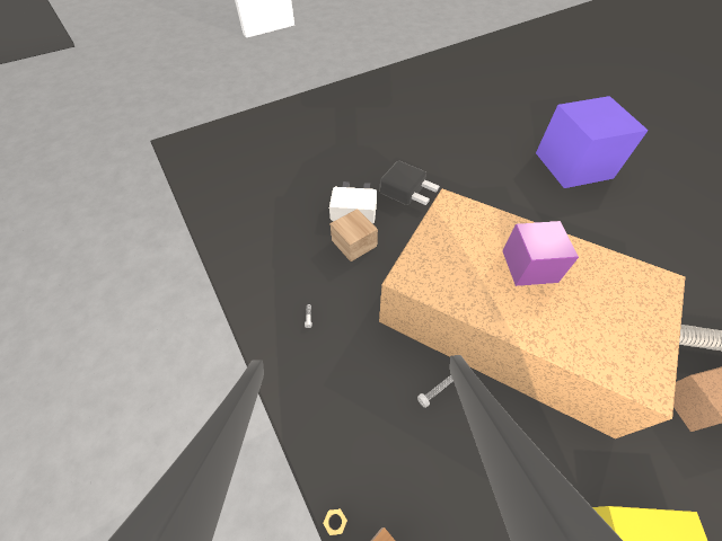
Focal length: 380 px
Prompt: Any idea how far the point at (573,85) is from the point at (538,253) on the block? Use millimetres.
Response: 411 mm

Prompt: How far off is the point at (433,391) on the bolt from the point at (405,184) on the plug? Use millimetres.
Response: 204 mm

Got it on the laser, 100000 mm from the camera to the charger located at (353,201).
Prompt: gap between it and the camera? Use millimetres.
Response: It looks closer to 364 mm, so I'd double-check that 100000 mm.

